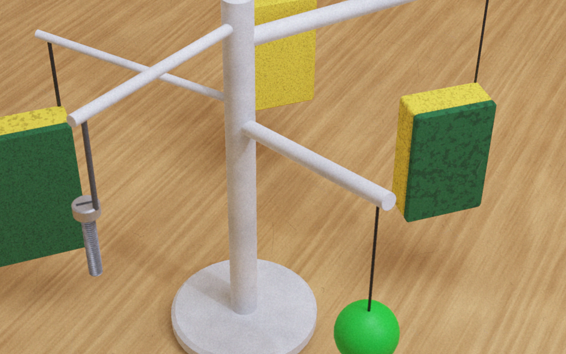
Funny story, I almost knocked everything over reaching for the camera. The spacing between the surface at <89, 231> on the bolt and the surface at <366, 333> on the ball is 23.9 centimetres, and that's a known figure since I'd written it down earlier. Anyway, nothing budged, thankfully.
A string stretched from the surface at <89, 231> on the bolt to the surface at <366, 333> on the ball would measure 23.9 centimetres.
